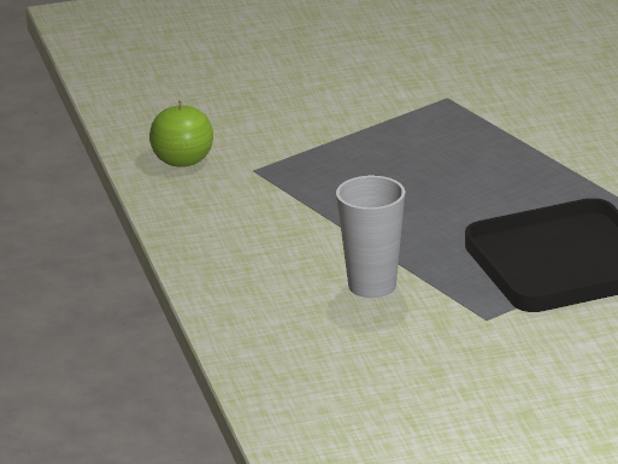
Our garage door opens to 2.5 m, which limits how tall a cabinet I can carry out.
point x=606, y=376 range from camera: 3.4 m
